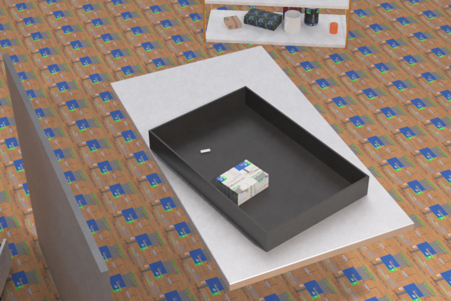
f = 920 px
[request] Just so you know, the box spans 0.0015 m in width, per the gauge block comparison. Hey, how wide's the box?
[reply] About 0.14 m, going by the photo. Is 0.0015 m a typo?
